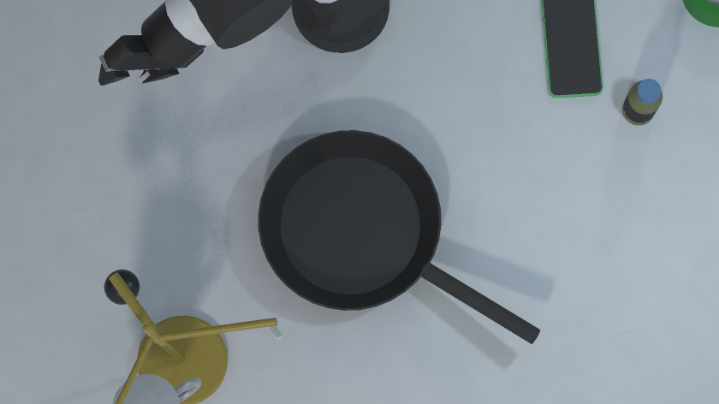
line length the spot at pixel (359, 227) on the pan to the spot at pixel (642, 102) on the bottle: 0.4 m.
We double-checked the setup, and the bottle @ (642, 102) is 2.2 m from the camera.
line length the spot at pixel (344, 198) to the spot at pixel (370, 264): 0.1 m.
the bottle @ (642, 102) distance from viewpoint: 2.2 m.
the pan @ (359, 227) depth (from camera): 2.3 m.
